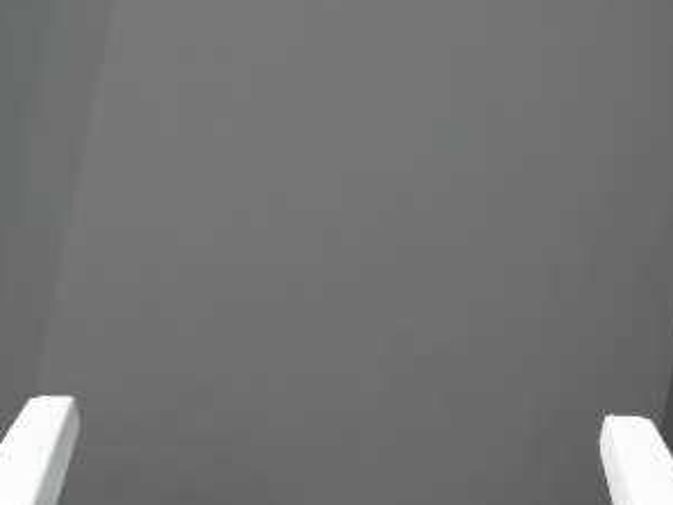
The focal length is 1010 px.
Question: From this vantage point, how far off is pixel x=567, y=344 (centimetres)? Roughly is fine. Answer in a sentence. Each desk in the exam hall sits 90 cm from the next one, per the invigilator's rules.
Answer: It's roughly 21 cm from the lens.

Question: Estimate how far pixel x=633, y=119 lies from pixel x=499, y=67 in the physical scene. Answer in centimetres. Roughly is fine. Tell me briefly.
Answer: Roughly 3 cm.

